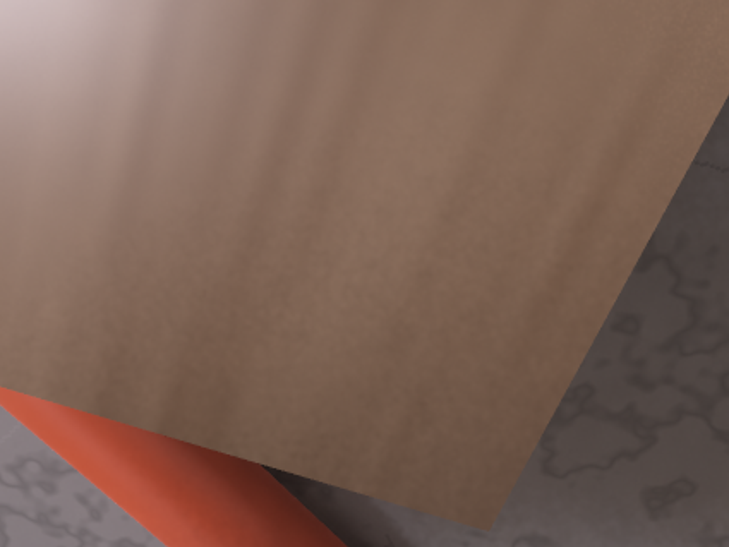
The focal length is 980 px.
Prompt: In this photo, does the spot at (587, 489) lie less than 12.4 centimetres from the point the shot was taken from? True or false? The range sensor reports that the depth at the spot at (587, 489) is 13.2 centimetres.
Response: false

